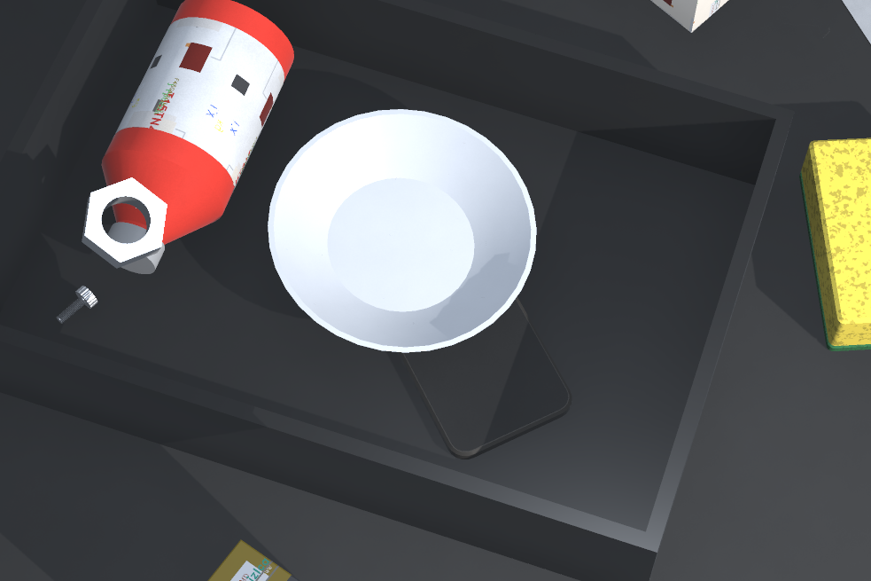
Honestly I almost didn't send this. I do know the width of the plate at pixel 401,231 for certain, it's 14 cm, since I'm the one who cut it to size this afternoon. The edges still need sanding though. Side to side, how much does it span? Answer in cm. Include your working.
True size ≈ 14.0 cm (your figure)
There's nothing to calculate: the width is 14.0 cm.
